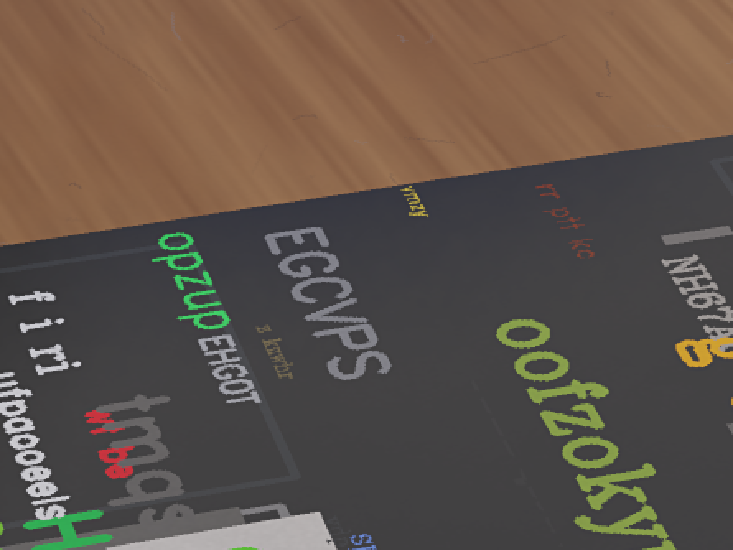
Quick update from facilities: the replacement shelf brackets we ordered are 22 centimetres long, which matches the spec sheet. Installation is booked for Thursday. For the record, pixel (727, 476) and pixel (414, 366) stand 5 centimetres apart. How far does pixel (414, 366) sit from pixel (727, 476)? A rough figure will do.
I'll go with the given 5 centimetres.

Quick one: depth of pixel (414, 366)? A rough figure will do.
Depth: 59 centimetres.

